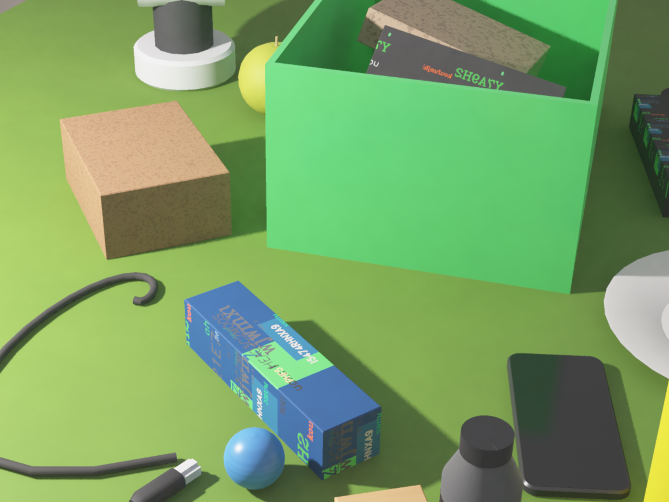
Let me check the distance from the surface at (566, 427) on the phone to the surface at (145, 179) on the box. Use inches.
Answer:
16.1
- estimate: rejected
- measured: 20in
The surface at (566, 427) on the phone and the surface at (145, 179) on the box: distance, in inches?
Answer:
20
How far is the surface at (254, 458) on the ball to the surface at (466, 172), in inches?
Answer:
15.4
